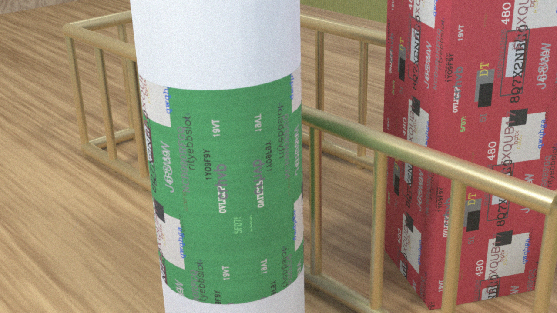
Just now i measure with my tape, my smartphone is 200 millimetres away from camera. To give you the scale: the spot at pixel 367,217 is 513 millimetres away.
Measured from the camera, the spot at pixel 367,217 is 513 millimetres away.
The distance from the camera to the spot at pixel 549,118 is 381 millimetres.
